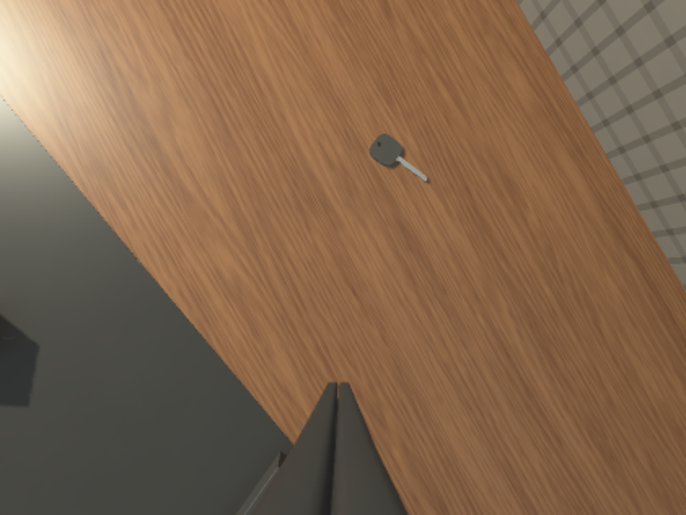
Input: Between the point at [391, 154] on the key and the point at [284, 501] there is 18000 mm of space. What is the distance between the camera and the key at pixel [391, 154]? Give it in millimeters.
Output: Approx. 367 mm
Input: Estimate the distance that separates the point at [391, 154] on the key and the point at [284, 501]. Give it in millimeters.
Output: About 306 mm, going by the photo. Is 18000 mm a typo?
